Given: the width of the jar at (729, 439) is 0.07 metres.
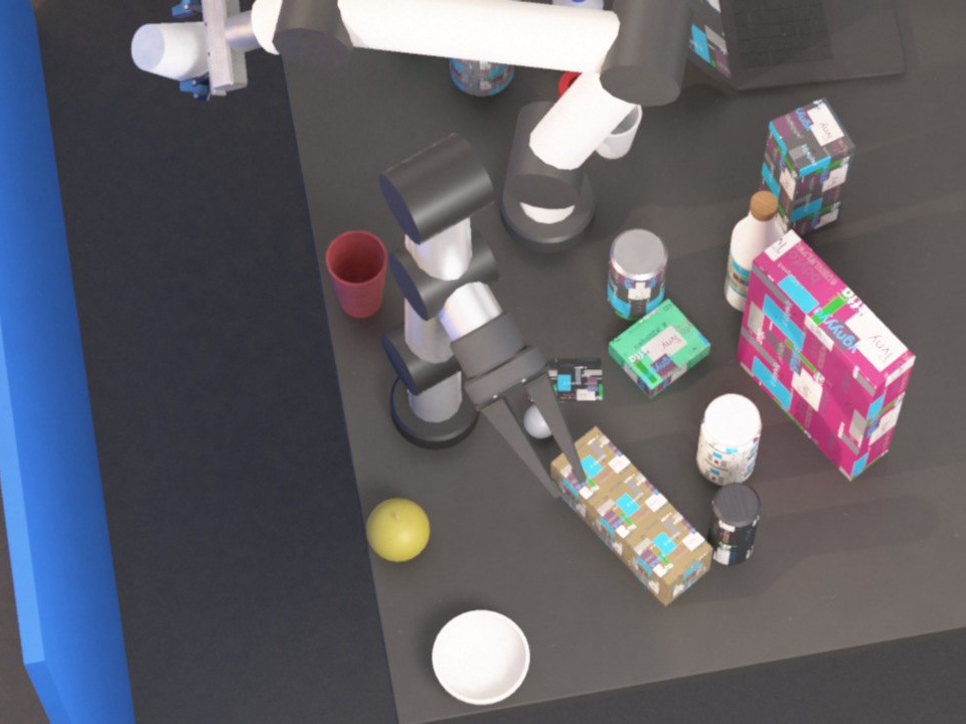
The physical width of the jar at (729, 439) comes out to 0.07 metres.
